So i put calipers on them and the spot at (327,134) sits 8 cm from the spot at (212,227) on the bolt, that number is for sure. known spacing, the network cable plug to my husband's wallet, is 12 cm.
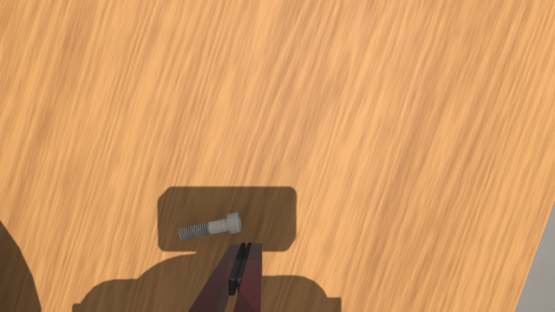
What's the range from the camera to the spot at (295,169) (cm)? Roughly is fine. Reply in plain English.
Depth: 18 cm.
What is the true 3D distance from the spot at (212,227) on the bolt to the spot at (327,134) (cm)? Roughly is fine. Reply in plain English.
That's given as 8 cm.
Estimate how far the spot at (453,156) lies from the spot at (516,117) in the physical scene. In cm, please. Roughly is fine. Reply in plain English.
I get 4 cm.
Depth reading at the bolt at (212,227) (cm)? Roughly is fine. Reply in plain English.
The camera is 18 cm from the bolt at (212,227).
